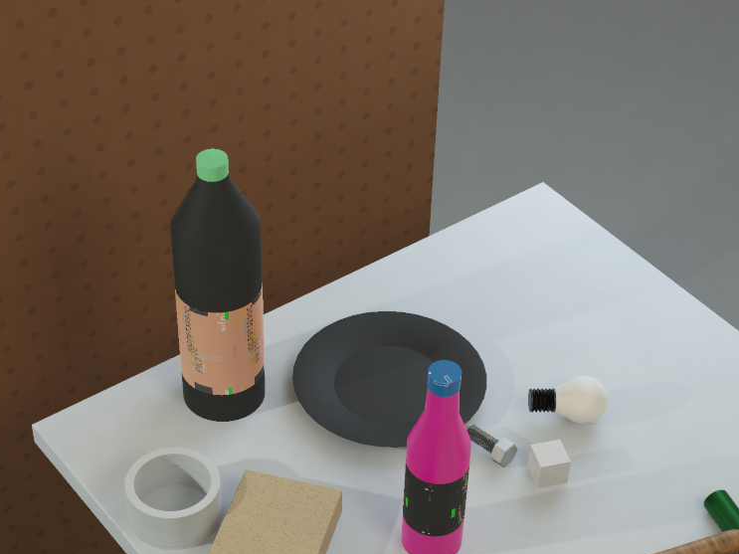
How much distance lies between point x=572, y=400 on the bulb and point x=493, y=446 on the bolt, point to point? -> They're about 0.3 ft apart.
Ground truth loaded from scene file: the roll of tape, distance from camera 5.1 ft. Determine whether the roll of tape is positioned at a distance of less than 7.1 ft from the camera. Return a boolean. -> True
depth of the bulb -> The camera is 5.2 ft from the bulb.
